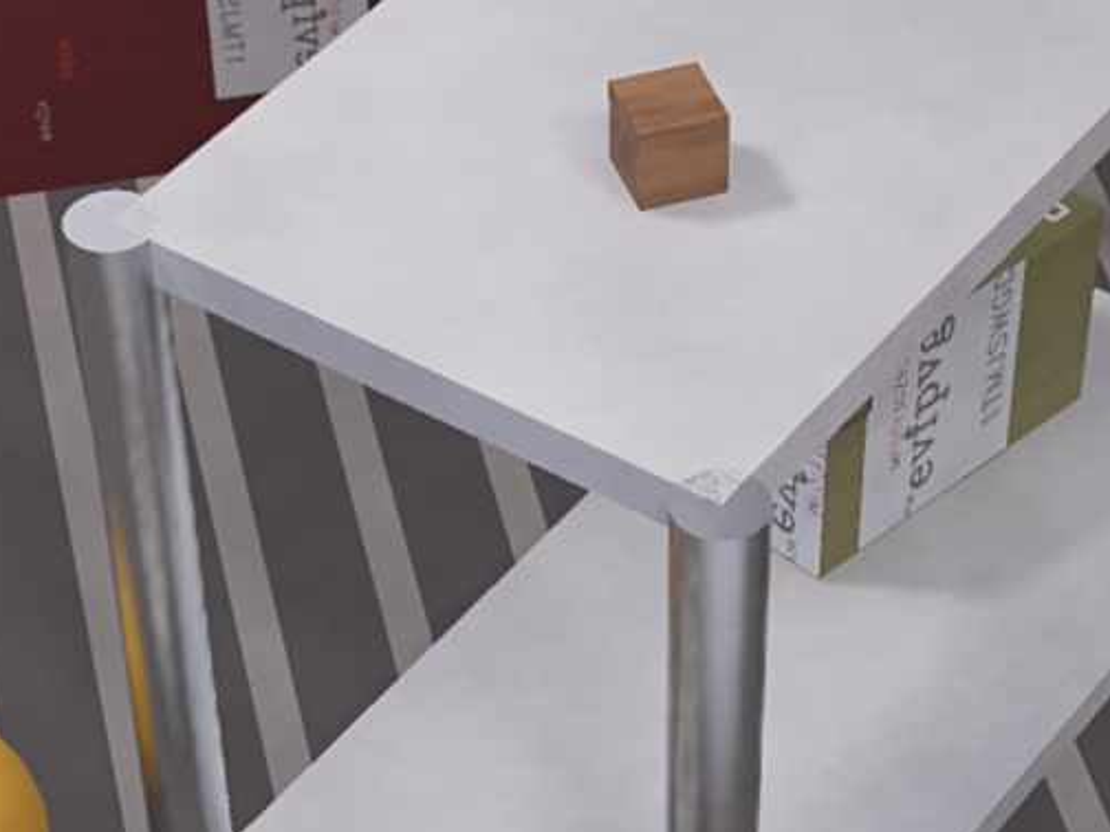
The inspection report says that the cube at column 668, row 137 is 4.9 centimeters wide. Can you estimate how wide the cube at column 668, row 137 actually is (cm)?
4.9cm.
